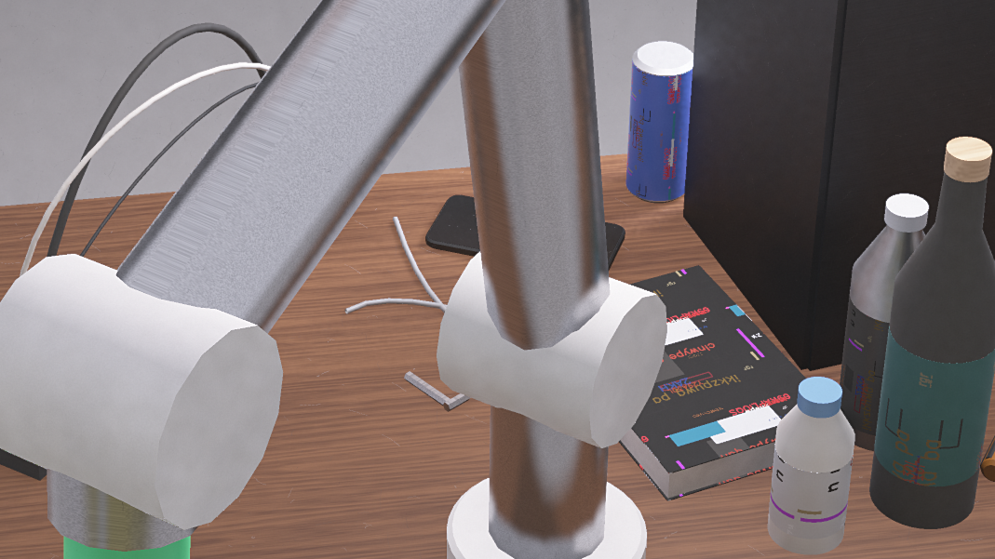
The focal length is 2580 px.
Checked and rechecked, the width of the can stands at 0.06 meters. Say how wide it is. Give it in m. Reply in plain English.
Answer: The span of the can from edge to edge is 0.06 meters.
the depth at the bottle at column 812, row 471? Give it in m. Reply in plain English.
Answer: The camera is separated from the bottle at column 812, row 471 by 2.19 meters.
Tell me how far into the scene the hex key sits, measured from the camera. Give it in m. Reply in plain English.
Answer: In camera coordinates, the hex key has a depth of 2.42 meters.
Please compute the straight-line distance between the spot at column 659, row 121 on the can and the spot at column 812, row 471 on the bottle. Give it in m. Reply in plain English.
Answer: As the crow flies, the spot at column 659, row 121 on the can to the spot at column 812, row 471 on the bottle is 0.55 meters.
